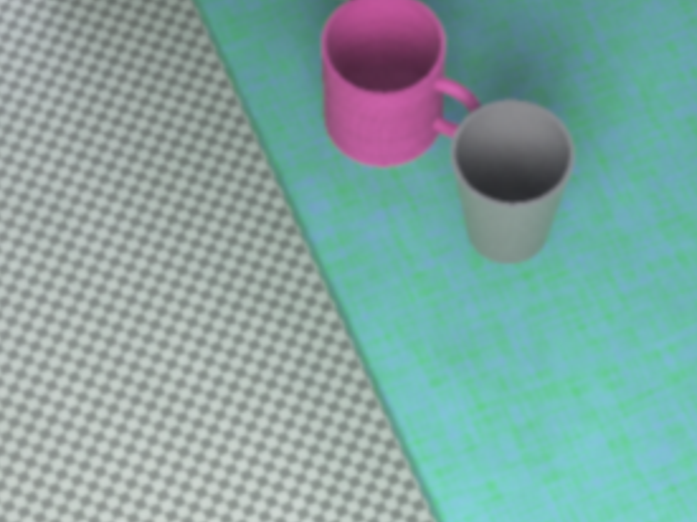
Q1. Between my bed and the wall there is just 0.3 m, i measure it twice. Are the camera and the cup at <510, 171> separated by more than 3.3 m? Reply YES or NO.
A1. NO

